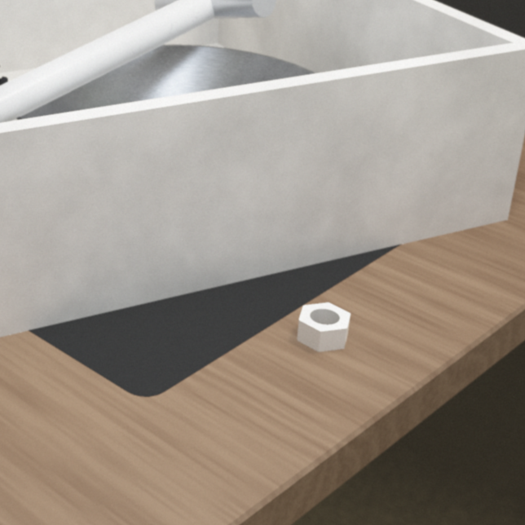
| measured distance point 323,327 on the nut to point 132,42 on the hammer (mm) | 301 |
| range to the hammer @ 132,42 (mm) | 779 |
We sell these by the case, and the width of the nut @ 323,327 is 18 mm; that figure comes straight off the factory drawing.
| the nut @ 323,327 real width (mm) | 18 |
